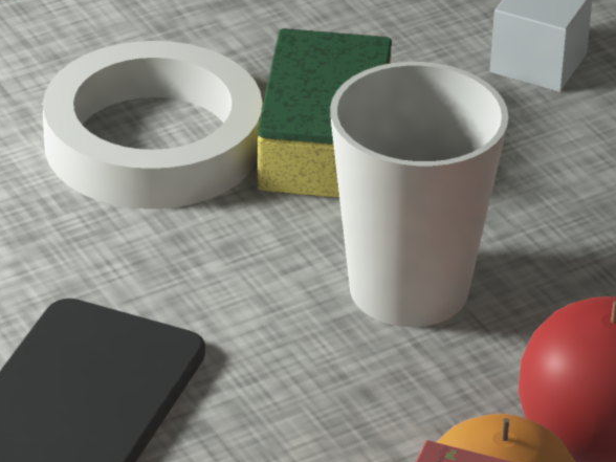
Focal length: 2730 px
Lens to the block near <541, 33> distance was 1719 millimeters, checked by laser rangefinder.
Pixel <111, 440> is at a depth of 1459 millimeters.
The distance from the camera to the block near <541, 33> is 1719 millimeters.
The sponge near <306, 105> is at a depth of 1639 millimeters.
